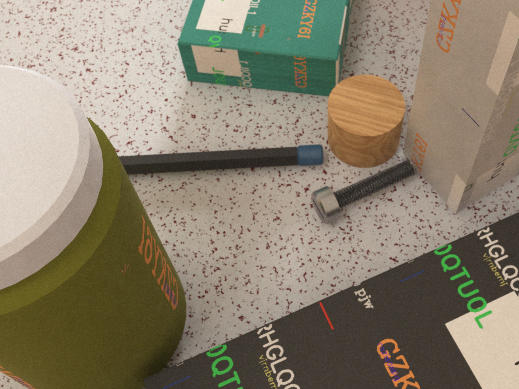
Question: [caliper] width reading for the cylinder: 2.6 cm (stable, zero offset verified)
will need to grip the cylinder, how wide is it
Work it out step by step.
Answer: Actual span ~ 2.6 cm (your figure)
No estimate is needed, so the answer is 2.6 cm.
